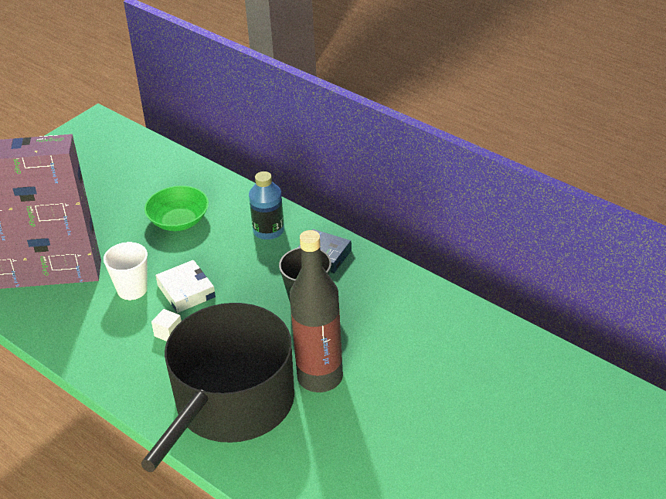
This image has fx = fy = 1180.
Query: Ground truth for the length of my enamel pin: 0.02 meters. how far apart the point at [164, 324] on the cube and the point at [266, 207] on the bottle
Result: 0.31 meters
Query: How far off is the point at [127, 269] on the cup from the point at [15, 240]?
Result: 0.2 meters
